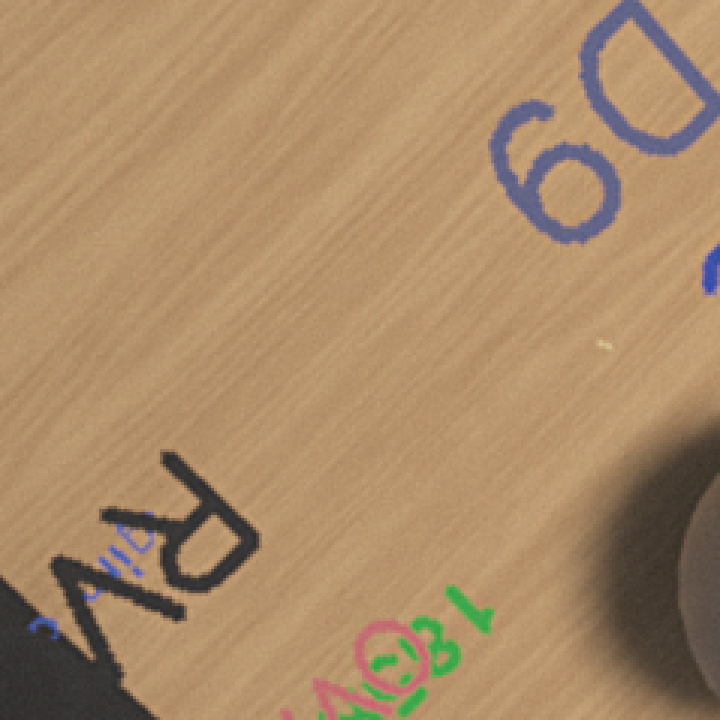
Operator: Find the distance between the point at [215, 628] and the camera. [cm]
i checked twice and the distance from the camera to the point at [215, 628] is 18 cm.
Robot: 18 cm
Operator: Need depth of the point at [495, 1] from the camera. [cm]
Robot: Around 17.9 cm
